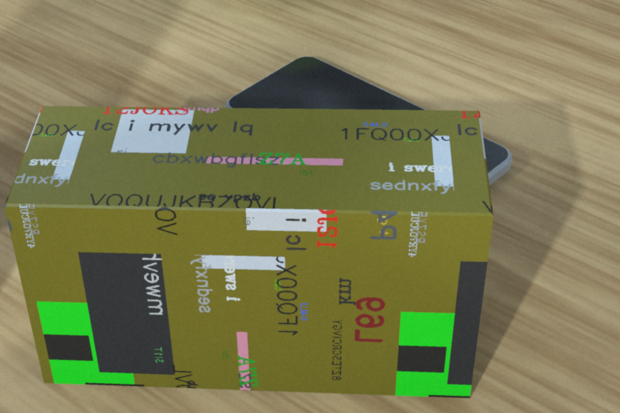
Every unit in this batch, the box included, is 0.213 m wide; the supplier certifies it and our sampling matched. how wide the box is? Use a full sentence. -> Edge to edge, the box spans 0.213 m.
